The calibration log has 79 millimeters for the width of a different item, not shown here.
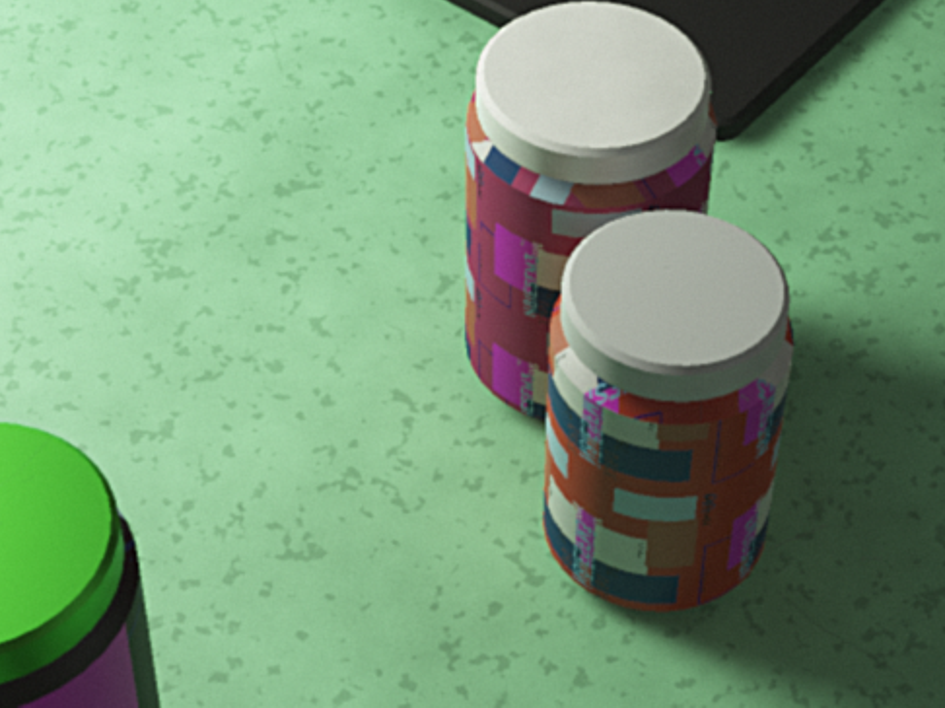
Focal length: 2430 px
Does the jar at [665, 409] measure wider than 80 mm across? No.
